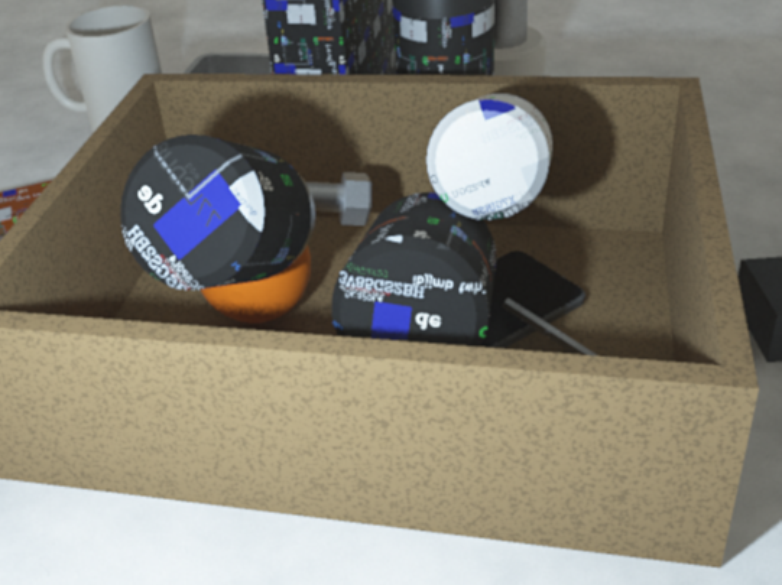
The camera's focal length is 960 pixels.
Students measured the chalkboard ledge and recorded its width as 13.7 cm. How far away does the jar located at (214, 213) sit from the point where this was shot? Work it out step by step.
Physical size ≈ 7.8 cm
Edges: (199, 287), (235, 143)
Apparent size = √((235 − 199)² + (287 − 143)²) = 148 px
Depth = focal length × physical size ÷ apparent size = 960 × 7.8 ÷ 148 = 50.6 cm
